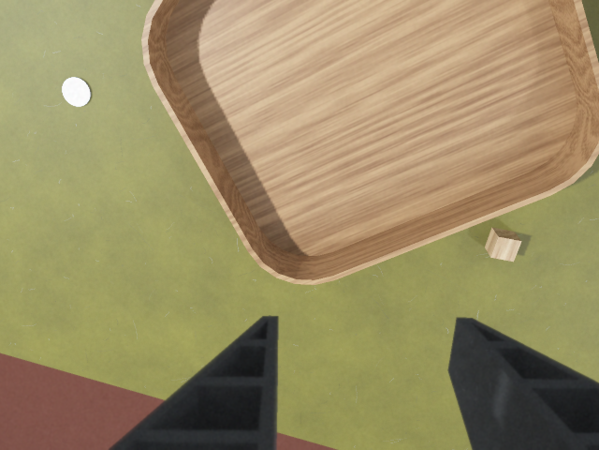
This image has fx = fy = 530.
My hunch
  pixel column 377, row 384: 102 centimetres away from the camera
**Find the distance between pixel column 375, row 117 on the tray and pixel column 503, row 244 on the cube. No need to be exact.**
15 centimetres

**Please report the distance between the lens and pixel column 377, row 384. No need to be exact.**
54 centimetres

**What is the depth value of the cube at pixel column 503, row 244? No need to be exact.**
45 centimetres

